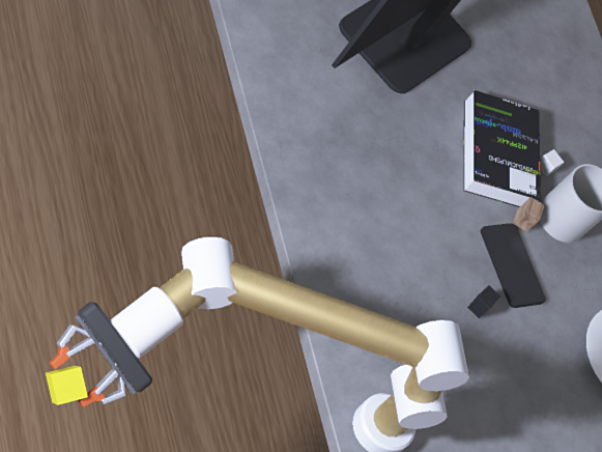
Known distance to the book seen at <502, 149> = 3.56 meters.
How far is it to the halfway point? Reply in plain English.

That would be 1.78 meters.

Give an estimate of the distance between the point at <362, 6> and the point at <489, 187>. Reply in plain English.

The direct distance between the point at <362, 6> and the point at <489, 187> works out to 0.48 meters.

